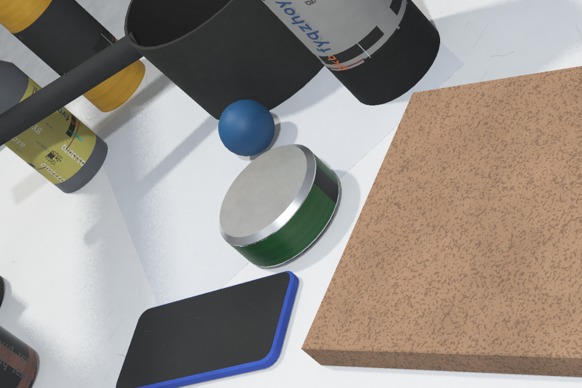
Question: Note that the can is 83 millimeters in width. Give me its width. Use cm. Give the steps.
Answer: Physical size ≈ 8.3 cm (as stated)
No estimate is needed, so the answer is 8.3 cm.
